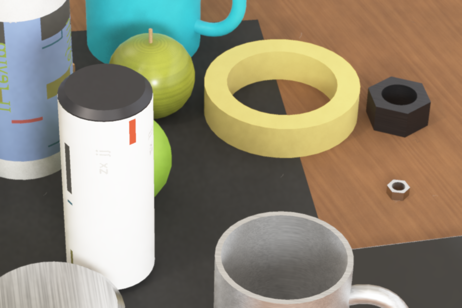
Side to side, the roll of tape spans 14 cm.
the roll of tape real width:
14 cm
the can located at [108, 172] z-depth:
113.7 cm
